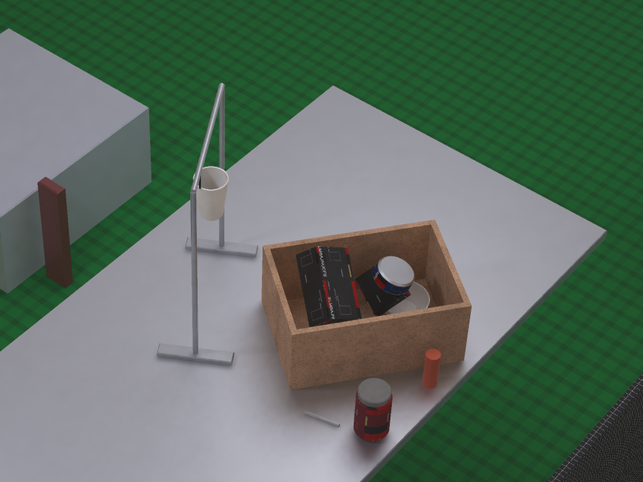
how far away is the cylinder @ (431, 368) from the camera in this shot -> Close to 3.72m.
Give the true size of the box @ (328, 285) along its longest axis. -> 0.16m or so.
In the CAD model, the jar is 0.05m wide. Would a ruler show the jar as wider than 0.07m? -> Nope
